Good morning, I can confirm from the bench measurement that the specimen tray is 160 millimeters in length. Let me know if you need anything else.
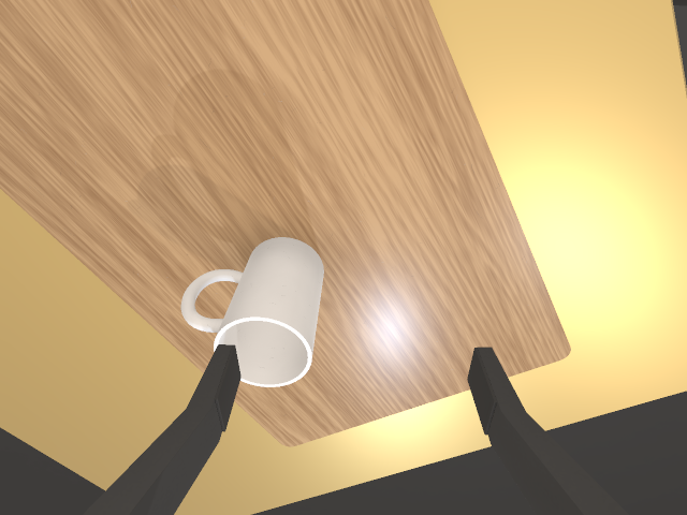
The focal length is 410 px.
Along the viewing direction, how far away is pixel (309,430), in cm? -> 50.5 cm
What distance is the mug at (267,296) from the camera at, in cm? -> 28.6 cm
